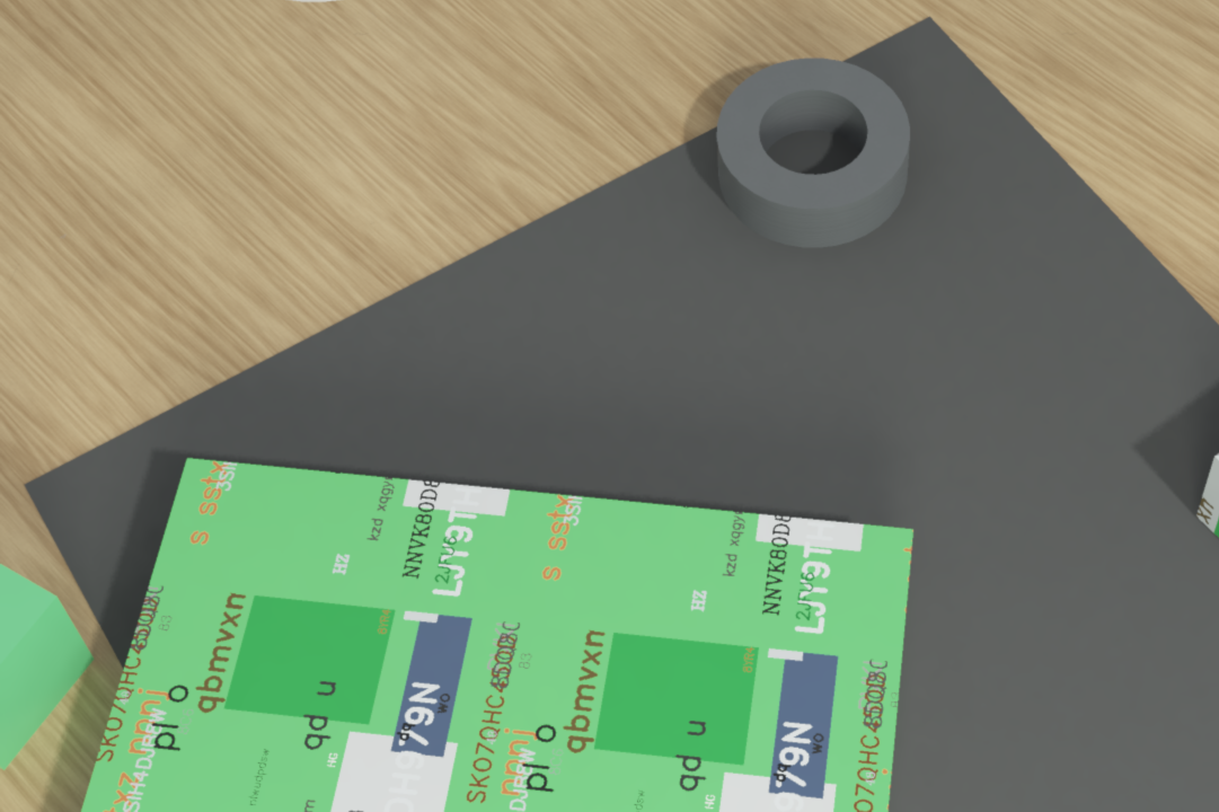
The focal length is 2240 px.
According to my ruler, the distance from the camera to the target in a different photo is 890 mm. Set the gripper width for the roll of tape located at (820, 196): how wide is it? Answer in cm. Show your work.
Distance ≈ 65.6 cm
Endpoints: (717, 152), (908, 152)
Span in pixels = 908 − 717 = 191 px
Actual span = distance × span in pixels ÷ focal length = 65.6 × 191 ÷ 2240 = 5.6 cm
